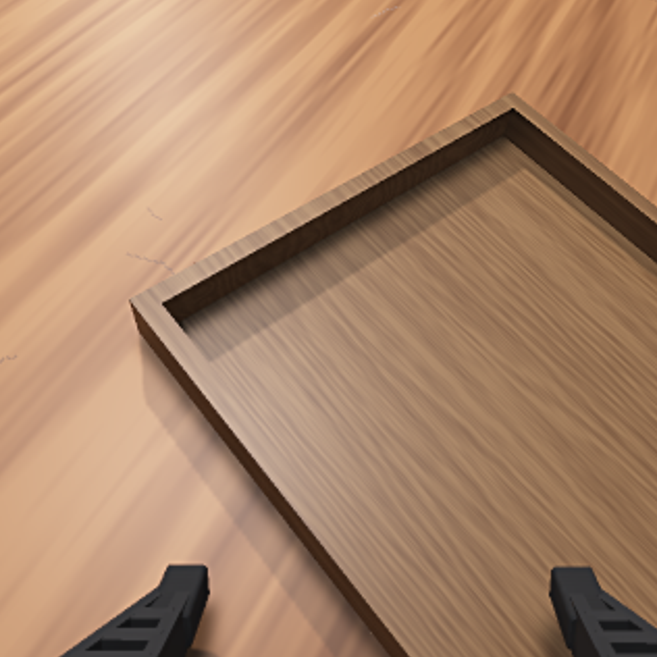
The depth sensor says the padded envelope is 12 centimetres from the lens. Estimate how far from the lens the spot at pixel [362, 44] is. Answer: around 25 centimetres
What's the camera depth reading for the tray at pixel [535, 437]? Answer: around 17.1 centimetres
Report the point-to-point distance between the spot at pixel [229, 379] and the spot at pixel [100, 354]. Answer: around 3.3 centimetres
